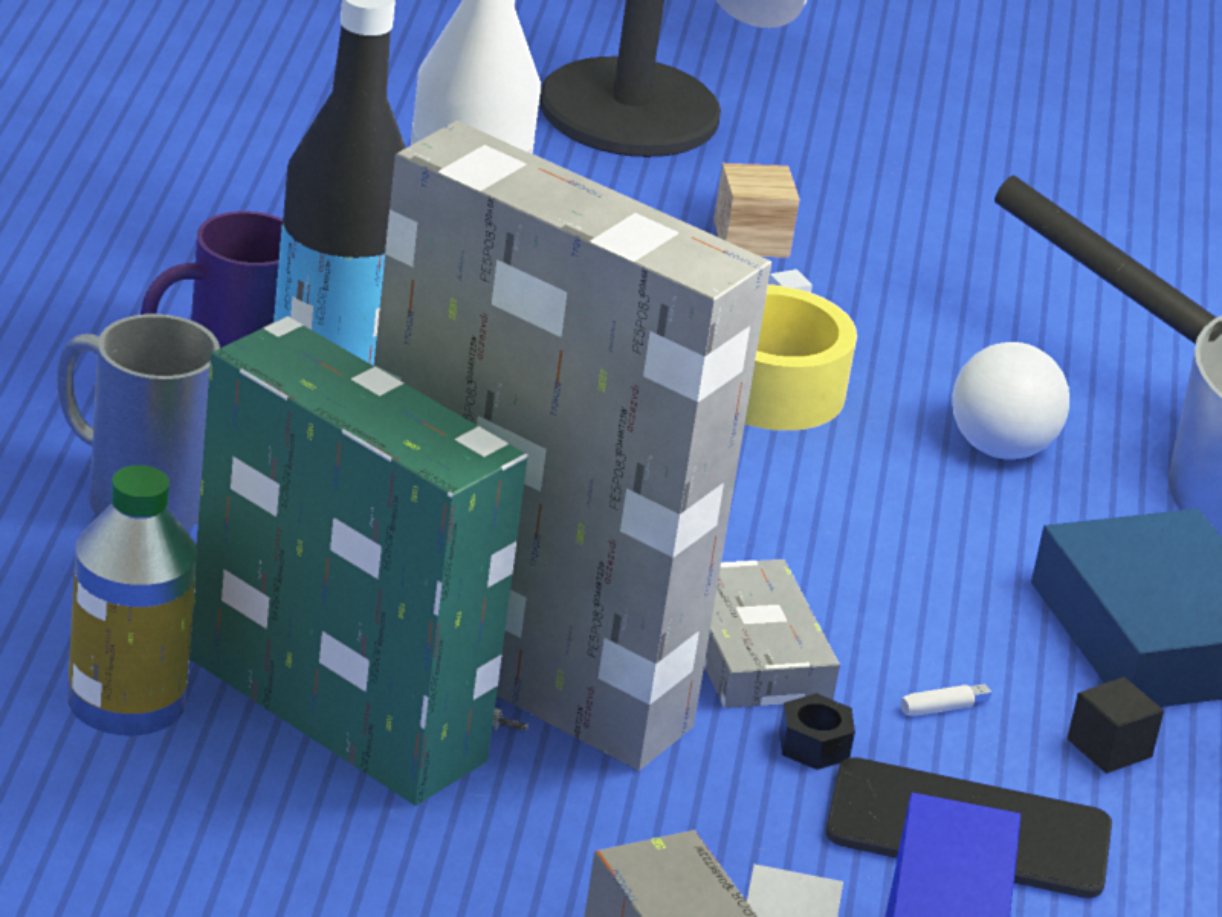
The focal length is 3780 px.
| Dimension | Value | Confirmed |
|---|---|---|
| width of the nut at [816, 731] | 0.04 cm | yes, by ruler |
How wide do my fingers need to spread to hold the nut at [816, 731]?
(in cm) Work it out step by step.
0.04 cm can't be right, so I'll go by the picture.
Distance ≈ 209.8 cm
Edges: (781, 724), (853, 738)
Size in the image = sqrt((853 - 781)^2 + (738 - 724)^2) = 73 px
Real size = distance * size in the image / focal length = 209.8 * 73 / 3780 = 4.1 cm
